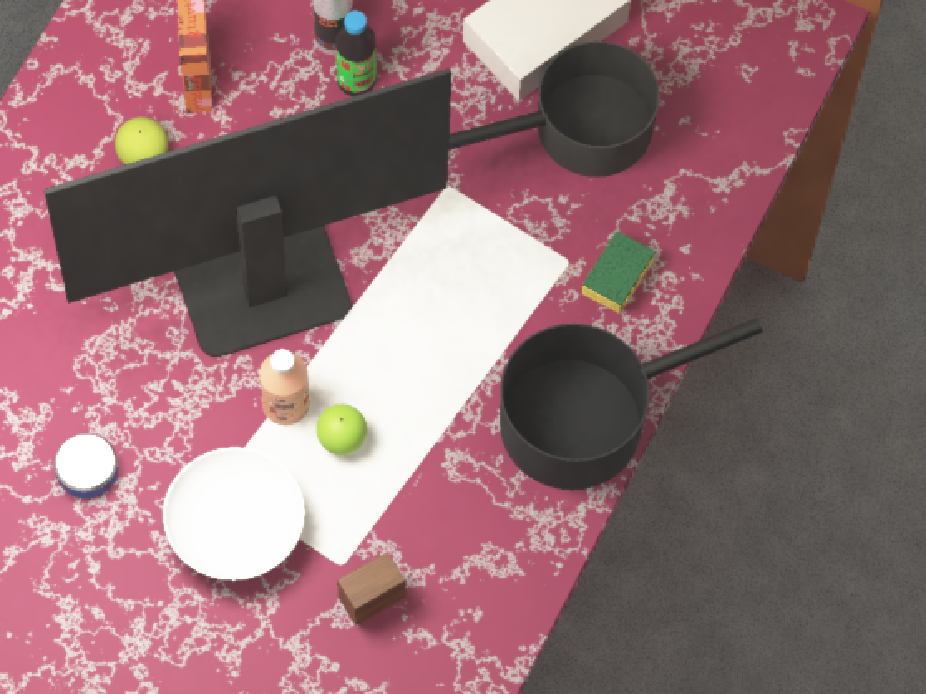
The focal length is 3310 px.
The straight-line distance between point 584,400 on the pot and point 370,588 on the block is 0.42 metres.
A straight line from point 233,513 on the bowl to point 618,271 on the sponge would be 0.63 metres long.
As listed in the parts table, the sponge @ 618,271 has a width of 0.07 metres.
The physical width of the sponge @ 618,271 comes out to 0.07 metres.
